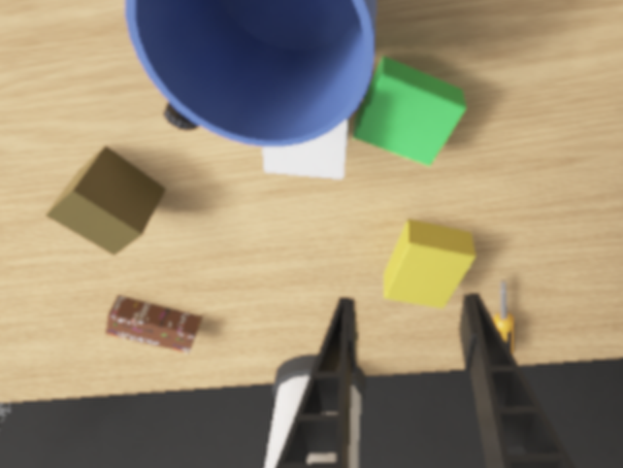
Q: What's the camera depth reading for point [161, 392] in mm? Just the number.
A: 799
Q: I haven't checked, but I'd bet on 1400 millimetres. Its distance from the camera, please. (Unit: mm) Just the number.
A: 799
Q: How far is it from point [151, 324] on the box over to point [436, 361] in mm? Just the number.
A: 252
